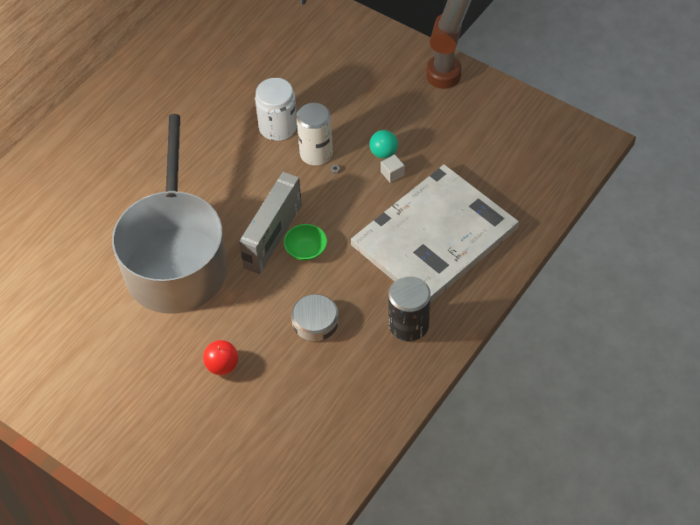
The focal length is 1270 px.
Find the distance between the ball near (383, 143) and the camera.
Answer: 249 cm
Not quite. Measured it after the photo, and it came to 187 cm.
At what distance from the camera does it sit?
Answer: 187 cm
